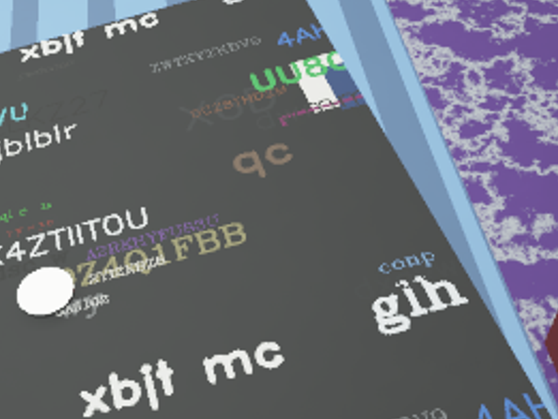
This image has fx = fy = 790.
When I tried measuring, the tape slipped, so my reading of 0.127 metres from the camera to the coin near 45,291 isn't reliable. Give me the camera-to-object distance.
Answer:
That's 0.285 metres.
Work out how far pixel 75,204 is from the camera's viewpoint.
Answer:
I'd estimate 0.317 metres.
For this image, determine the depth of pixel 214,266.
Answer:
Its depth is about 0.293 metres.
